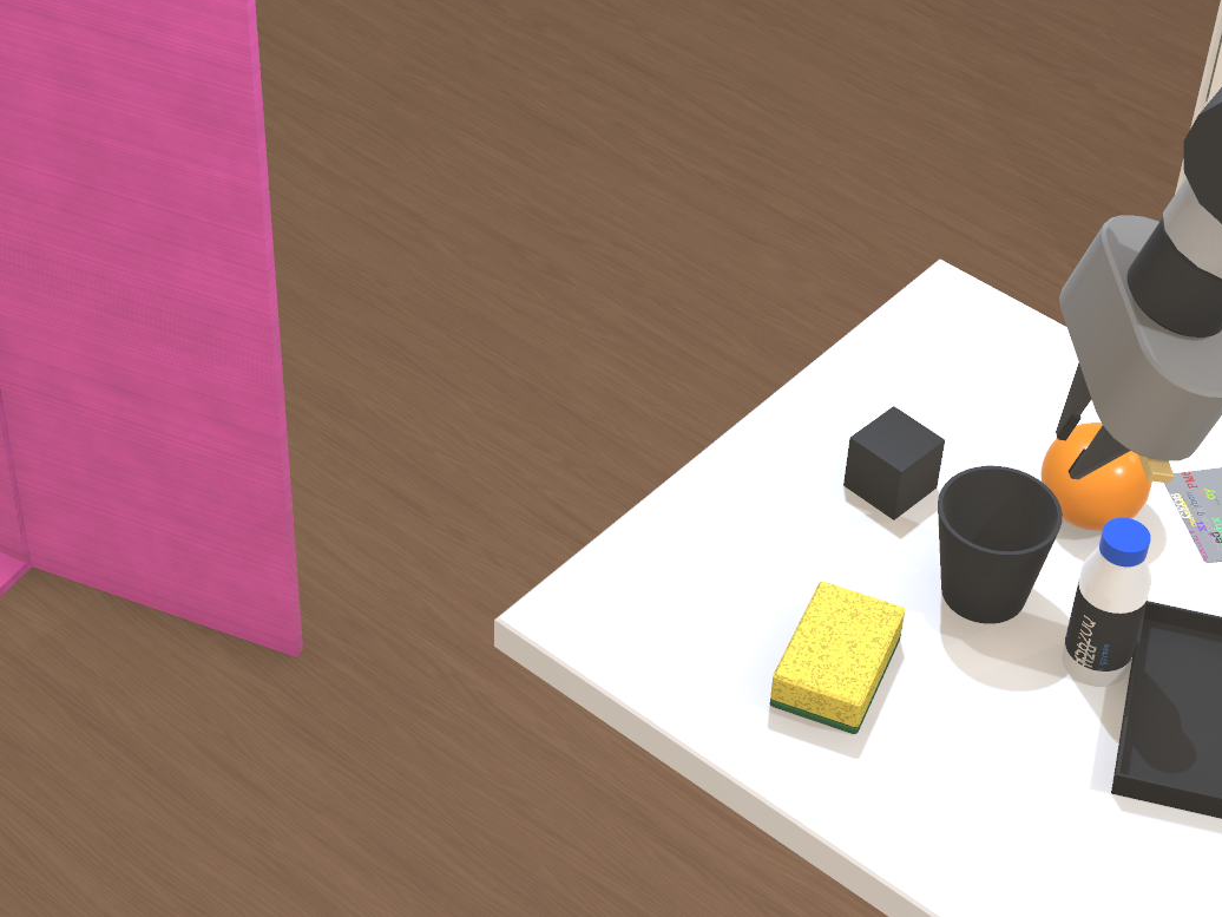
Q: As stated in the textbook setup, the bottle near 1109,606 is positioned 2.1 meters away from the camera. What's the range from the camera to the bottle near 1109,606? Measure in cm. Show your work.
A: Distance = 210.0 cm (from the question)
No estimate is needed, so the answer is 210.0 cm.
